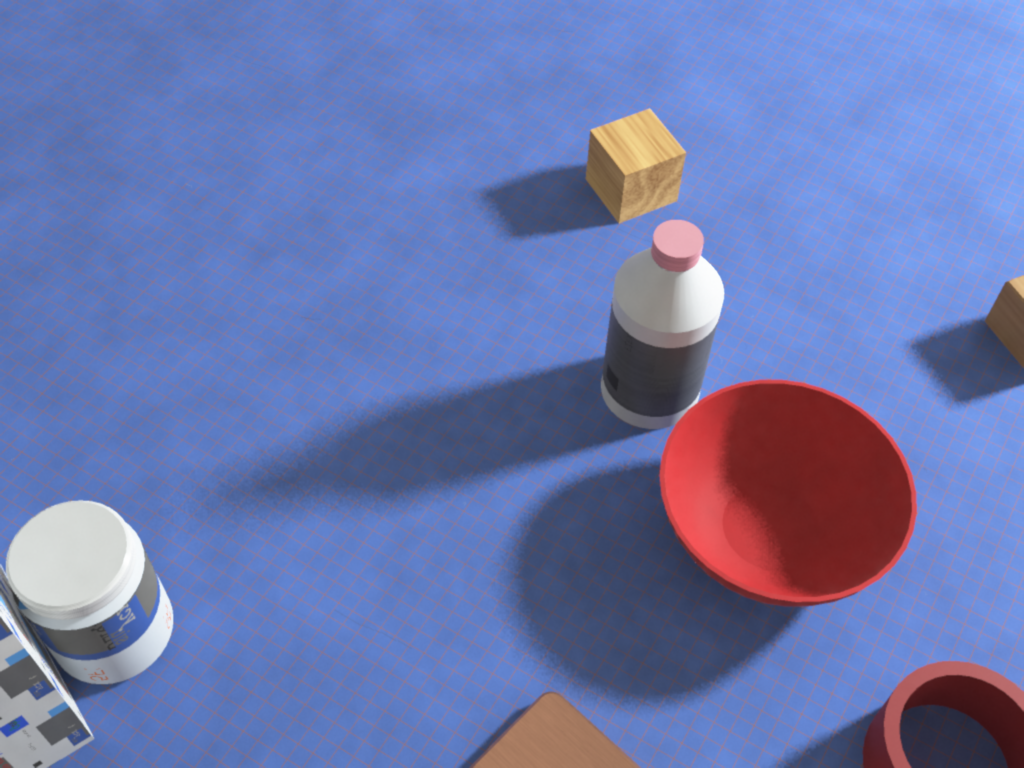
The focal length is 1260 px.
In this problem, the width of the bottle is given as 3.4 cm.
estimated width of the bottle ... 3.4 cm.
